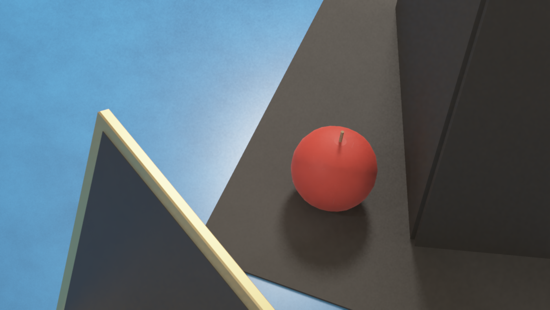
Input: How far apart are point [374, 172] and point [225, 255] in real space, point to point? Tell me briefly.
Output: As the crow flies, point [374, 172] to point [225, 255] is 0.311 m.
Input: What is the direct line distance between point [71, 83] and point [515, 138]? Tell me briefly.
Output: The vector from point [71, 83] to point [515, 138] has a length of 0.378 m.
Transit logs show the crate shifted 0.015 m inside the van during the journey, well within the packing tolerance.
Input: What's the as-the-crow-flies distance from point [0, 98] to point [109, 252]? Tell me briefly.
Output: Measured in 3D, the distance from point [0, 98] to point [109, 252] is 0.301 m.
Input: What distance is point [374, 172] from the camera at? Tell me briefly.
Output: Point [374, 172] is at a depth of 1.111 m.
